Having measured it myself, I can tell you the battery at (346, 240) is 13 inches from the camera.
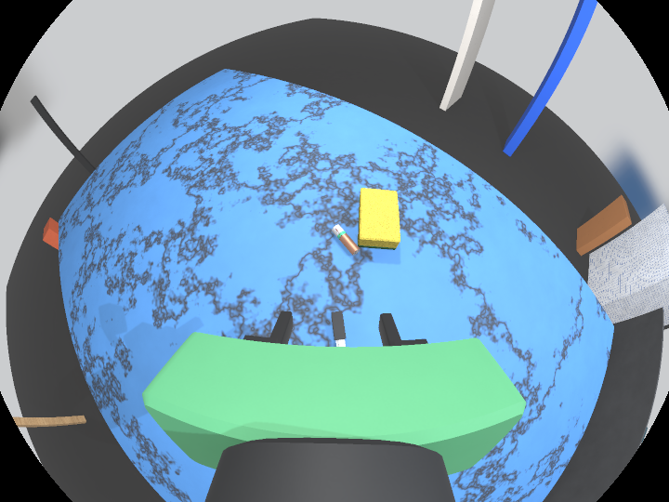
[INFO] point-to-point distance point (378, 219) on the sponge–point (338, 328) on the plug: 6.4 inches
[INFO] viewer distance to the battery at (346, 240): 13 inches
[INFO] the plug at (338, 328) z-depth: 11.2 inches
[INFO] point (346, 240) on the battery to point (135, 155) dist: 28 inches
